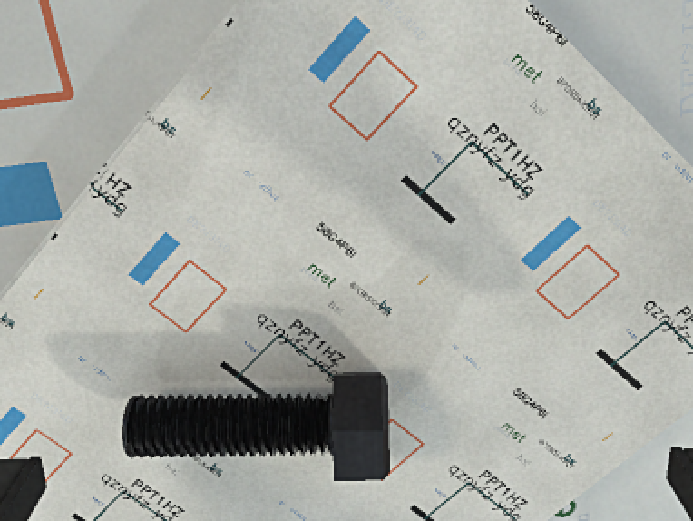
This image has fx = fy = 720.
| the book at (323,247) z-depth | 13.5 cm |
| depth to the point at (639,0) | 14.8 cm |
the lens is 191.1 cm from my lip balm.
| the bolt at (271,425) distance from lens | 13.6 cm |
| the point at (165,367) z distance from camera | 14.7 cm |
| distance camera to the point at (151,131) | 12.7 cm |
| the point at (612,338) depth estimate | 14.2 cm |
